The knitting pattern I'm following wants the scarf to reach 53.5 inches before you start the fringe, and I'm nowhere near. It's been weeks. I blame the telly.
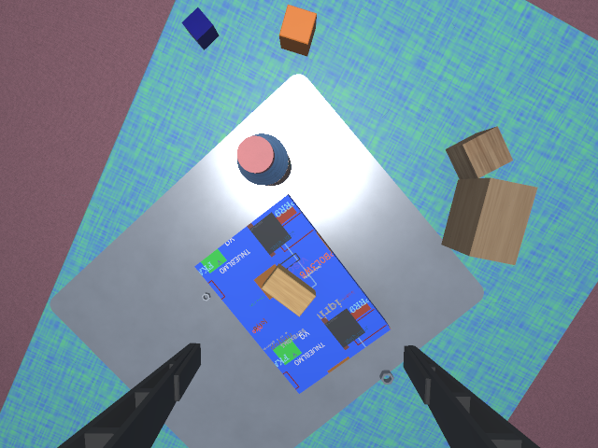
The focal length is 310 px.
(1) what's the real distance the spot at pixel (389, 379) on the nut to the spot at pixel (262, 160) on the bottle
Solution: approximately 14.1 inches
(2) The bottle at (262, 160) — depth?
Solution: approximately 10 inches
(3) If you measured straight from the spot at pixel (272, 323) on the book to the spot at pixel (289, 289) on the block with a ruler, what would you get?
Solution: approximately 2.4 inches
